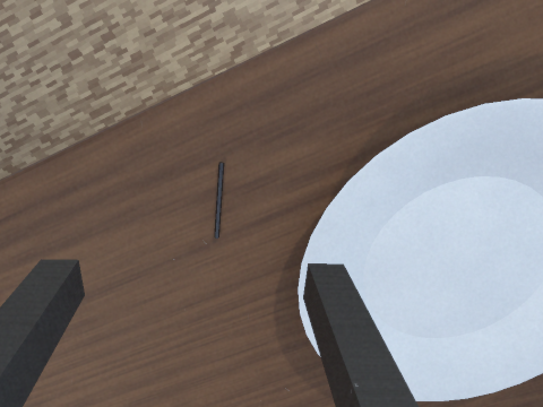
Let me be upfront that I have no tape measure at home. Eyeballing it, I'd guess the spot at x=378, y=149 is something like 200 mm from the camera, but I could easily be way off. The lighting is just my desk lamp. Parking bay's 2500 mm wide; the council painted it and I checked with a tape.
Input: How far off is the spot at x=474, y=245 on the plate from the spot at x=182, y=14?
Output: about 921 mm
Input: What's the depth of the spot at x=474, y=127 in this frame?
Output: about 215 mm
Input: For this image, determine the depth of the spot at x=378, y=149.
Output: about 232 mm
